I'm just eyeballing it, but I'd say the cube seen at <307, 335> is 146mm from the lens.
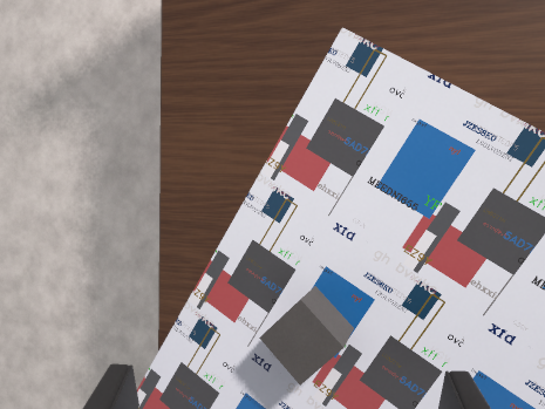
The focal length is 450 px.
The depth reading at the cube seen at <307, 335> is 175mm.
